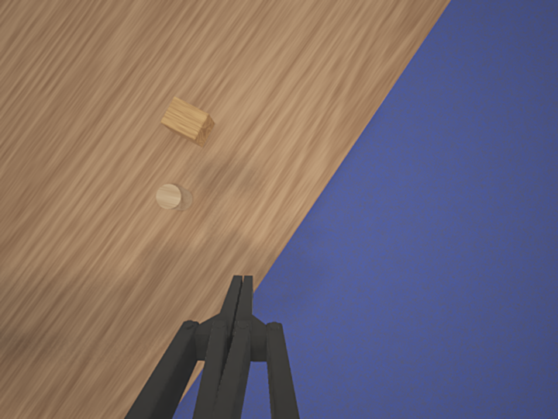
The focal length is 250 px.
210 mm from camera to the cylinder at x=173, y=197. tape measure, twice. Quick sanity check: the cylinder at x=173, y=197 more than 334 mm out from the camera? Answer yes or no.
No
